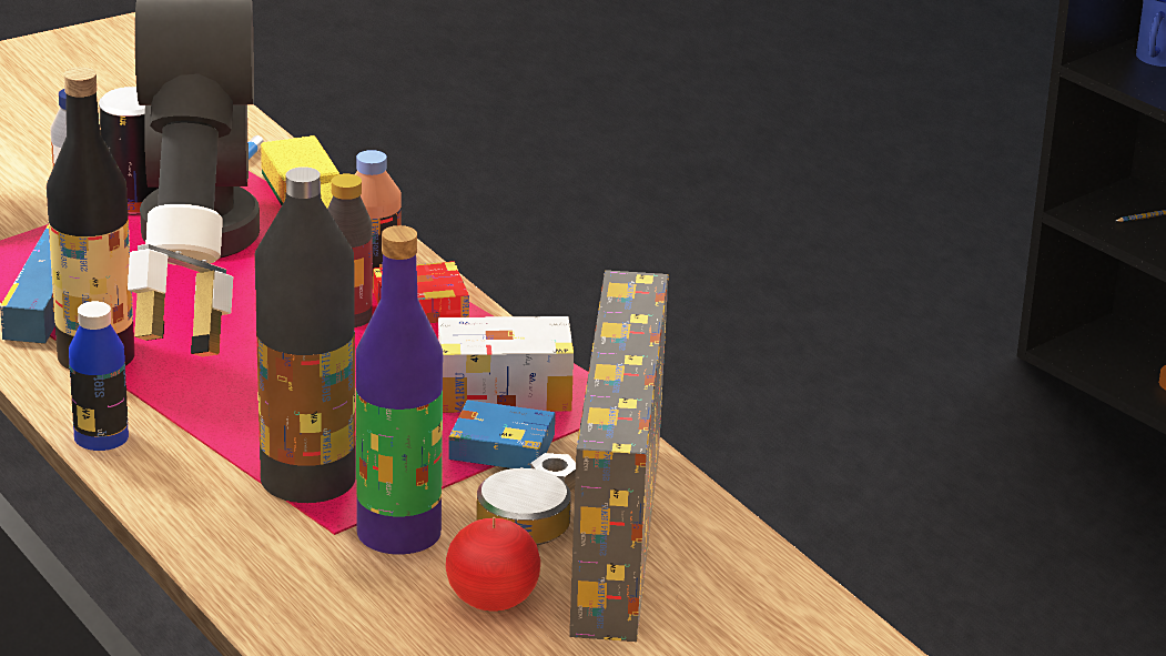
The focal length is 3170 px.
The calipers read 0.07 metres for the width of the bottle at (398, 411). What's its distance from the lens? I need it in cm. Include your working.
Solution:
Actual size = 7.0 cm (your figure)
Opposite edges: (356, 390), (442, 390)
Apparent size = 442 - 356 = 86 px
Distance from the camera = focal length · actual size / apparent size = 3170 · 7.0 / 86 = 258.0 cm
